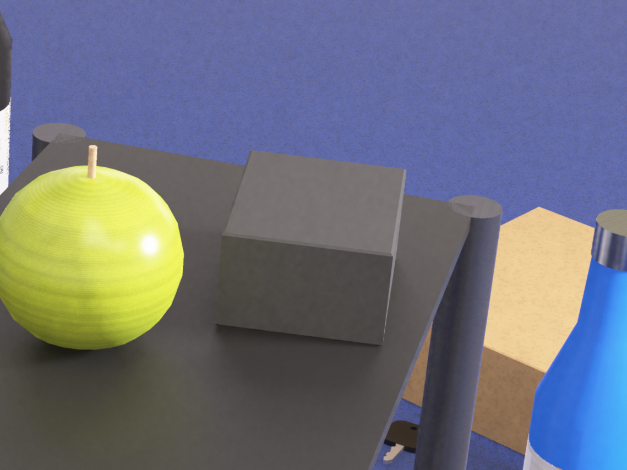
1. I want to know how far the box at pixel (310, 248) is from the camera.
About 0.66m
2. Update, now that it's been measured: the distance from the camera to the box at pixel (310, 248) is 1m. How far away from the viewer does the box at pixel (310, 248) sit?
1m
